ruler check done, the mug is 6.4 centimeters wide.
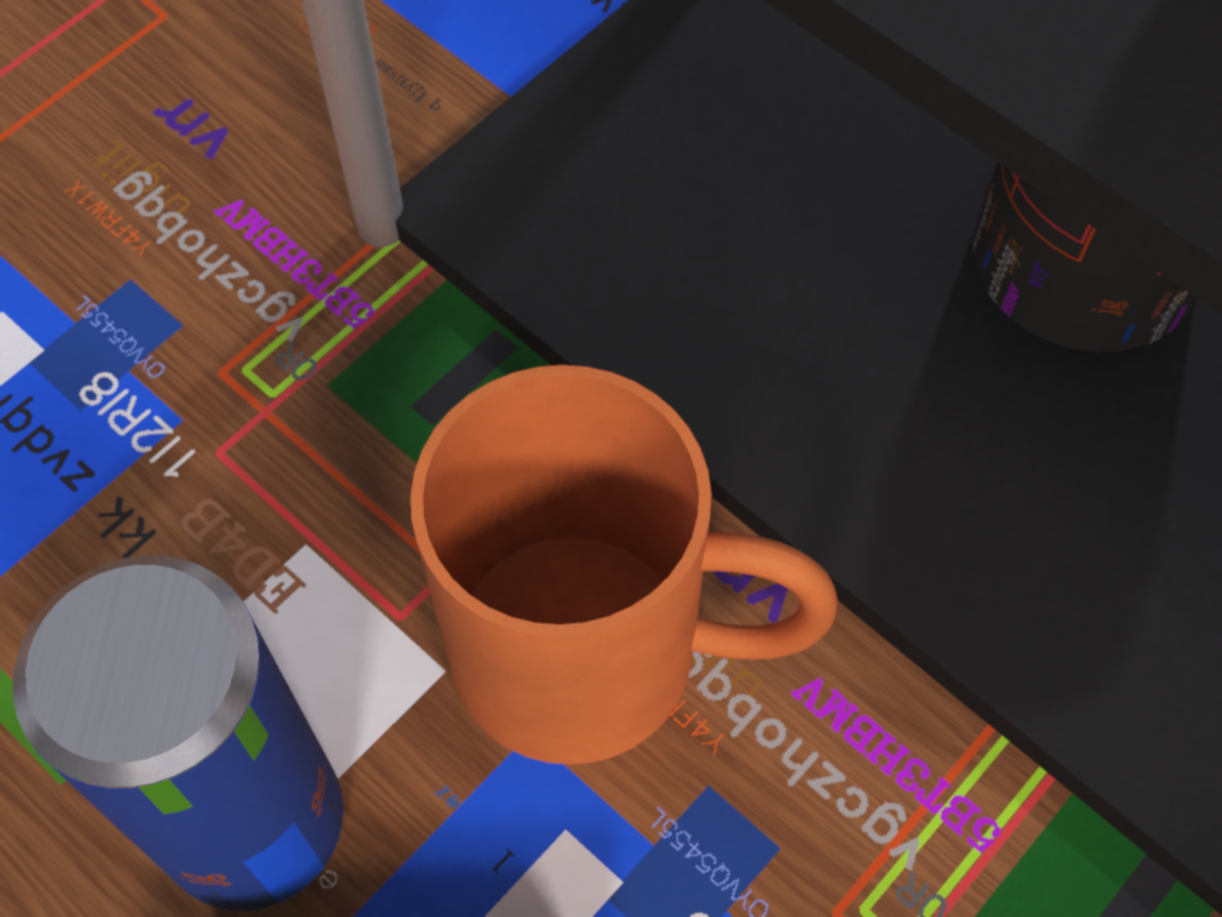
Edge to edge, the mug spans 6.4 centimeters.
